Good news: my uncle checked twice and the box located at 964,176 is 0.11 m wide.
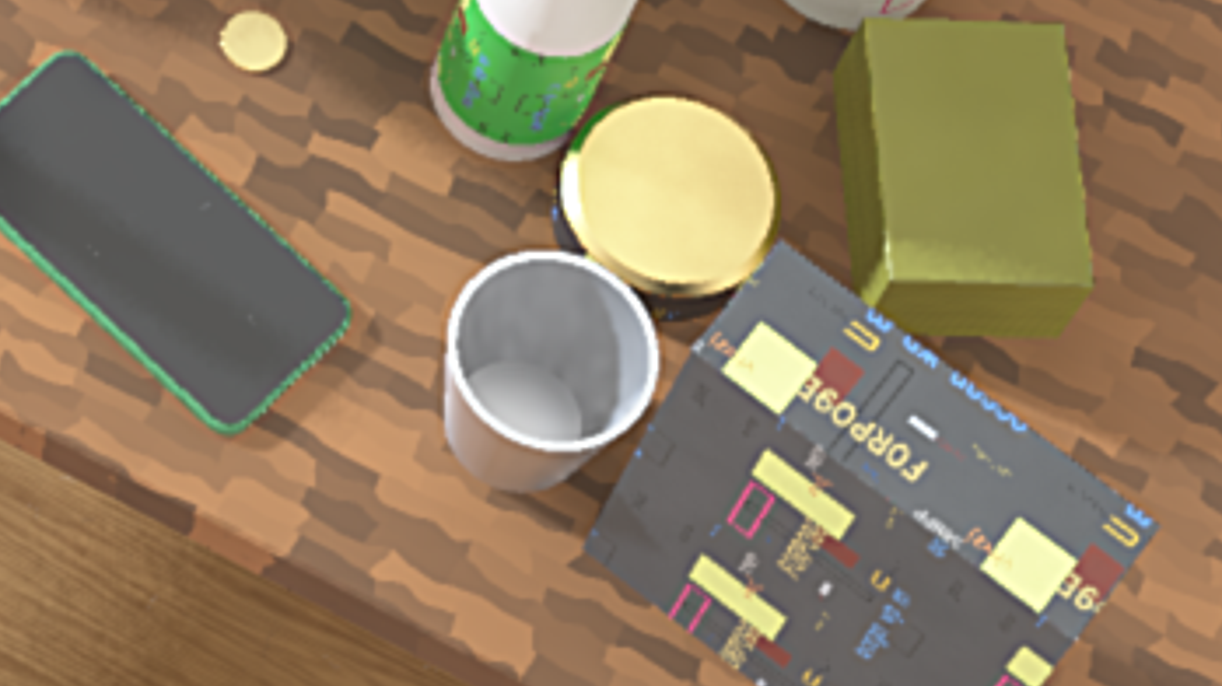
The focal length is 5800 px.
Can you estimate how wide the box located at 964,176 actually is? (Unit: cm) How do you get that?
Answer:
Actual size = 11.0 cm (given)
So the width is 11.0 cm.
